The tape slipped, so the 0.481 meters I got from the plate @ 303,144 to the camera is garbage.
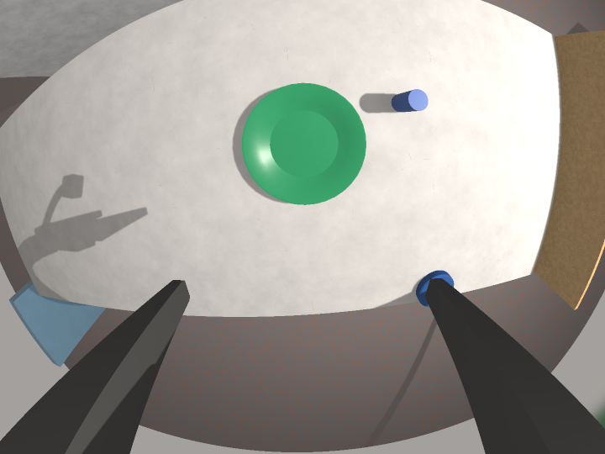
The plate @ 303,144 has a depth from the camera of 0.369 meters.
